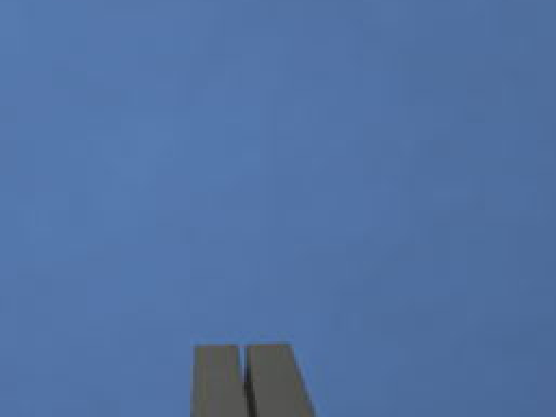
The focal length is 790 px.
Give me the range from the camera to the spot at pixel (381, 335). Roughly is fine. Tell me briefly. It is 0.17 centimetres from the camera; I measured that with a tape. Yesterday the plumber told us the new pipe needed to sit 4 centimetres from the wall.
That 0.17 centimetres doesn't fit this picture. I'd estimate 50 centimetres.
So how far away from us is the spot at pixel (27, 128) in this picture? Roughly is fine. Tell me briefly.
Roughly 38 centimetres from the viewpoint.
